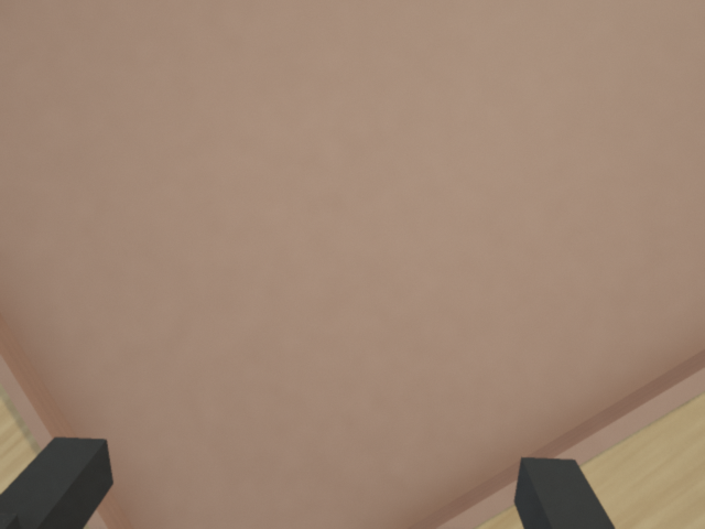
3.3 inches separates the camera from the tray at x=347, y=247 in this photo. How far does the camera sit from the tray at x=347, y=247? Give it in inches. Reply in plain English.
It's 3.3 inches away.
